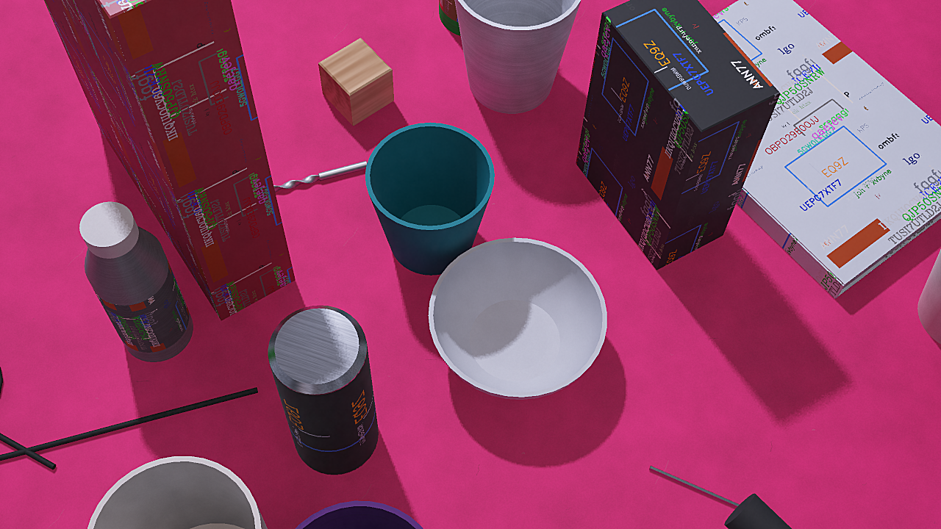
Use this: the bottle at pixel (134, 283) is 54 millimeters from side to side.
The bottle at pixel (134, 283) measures 54 millimeters across.
